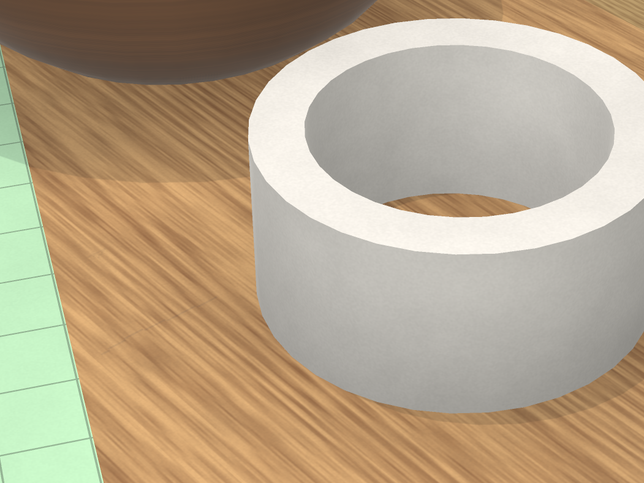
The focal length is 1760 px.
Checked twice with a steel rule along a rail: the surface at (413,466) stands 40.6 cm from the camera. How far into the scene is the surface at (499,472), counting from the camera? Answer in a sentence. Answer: The range from the camera to the surface at (499,472) is 40.4 cm.
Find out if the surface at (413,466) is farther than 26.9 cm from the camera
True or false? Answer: true
